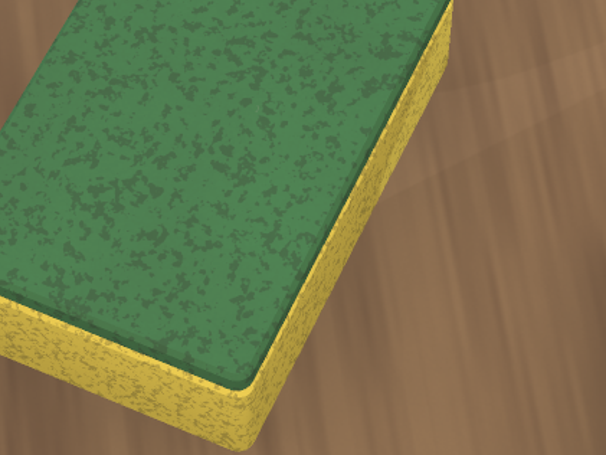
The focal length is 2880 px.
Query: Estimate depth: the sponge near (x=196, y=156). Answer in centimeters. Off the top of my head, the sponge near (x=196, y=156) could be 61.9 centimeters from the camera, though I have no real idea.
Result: Approximately 55.8 centimeters.
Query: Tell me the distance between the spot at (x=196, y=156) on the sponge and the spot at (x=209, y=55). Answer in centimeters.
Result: Approximately 2.4 centimeters.
